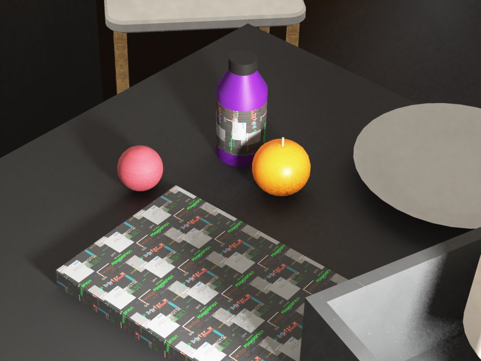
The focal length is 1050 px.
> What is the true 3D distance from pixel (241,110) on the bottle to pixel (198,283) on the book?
213 mm
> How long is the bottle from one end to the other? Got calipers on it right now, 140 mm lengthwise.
140 mm
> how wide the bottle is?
58 mm
